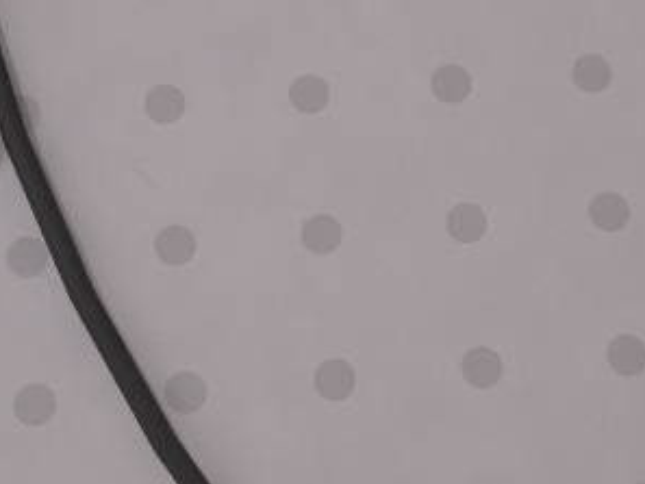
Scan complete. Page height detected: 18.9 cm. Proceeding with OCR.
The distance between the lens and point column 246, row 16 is 22.7 cm.
